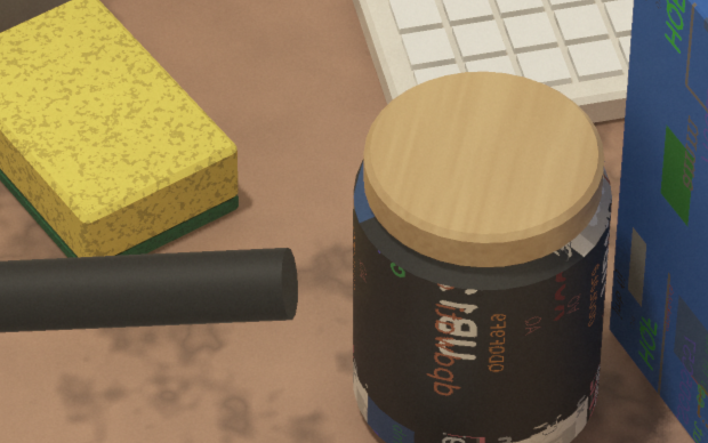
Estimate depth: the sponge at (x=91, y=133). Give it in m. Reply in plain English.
Its depth is about 1.4 m.
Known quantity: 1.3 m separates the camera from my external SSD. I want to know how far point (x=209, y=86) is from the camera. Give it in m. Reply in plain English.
Somewhere near 1.4 m.
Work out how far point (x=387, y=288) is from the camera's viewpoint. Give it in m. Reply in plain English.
I'd estimate 1.2 m.
